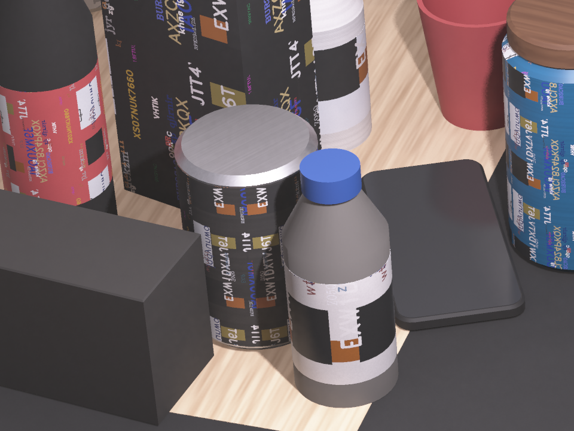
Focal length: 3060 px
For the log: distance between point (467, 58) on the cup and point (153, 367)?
About 0.3 meters
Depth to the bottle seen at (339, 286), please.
About 1.51 meters
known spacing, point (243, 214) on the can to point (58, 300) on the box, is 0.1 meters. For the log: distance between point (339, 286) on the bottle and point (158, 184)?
About 0.22 meters
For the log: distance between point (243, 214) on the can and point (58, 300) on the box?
0.1 meters
